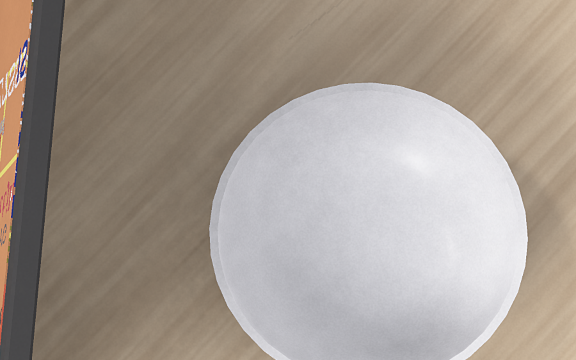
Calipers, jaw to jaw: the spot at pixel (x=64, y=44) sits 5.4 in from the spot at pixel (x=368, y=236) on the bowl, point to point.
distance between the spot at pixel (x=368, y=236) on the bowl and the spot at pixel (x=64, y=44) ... 5.4 in
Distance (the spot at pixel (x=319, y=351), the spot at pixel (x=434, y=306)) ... 1.8 in
